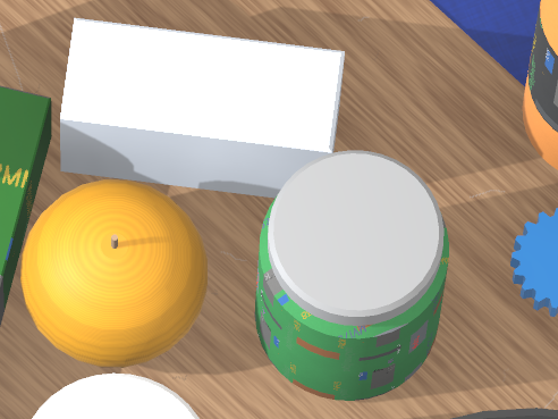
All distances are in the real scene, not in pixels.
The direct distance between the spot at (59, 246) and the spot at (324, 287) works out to 0.1 meters.
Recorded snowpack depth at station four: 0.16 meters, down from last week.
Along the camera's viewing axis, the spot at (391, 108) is 2.7 meters out.
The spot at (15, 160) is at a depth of 2.7 meters.
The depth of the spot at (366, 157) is 2.6 meters.
